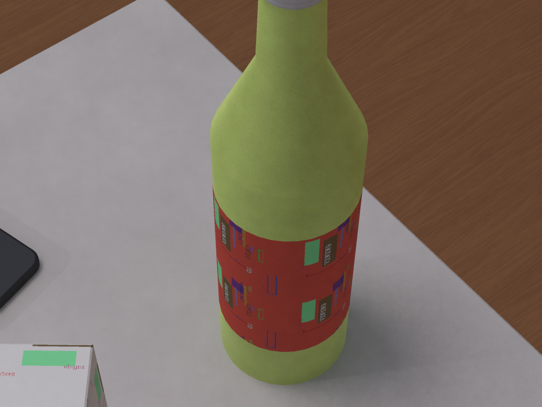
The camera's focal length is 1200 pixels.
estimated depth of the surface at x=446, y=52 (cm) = 194.9
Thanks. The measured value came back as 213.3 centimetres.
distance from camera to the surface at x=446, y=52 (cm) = 213.3
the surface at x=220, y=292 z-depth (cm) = 73.5
